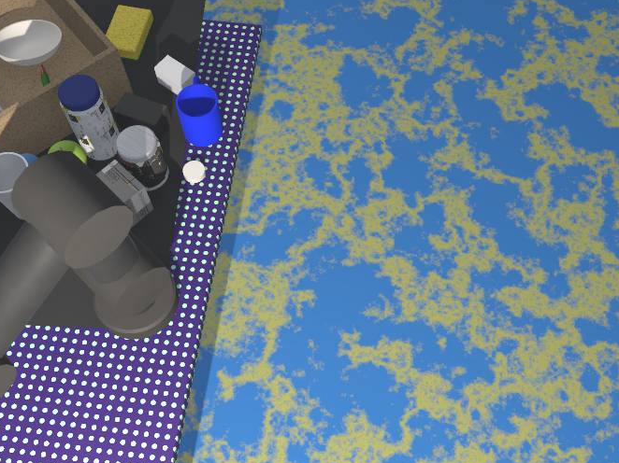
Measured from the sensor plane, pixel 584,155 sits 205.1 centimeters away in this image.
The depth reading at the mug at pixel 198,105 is 128.9 centimeters.
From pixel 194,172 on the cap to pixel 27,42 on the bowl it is 40.7 centimeters.
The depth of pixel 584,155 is 205.1 centimeters.
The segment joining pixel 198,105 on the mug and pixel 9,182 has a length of 31.7 centimeters.
